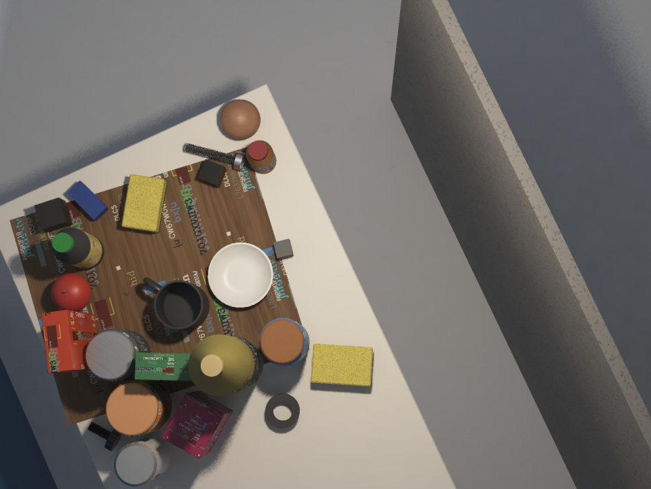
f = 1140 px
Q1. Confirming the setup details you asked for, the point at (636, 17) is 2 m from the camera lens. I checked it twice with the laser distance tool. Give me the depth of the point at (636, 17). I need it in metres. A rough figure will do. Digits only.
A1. 2

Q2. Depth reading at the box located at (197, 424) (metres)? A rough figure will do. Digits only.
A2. 1.4

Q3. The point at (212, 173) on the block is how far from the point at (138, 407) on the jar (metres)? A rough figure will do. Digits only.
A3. 0.3

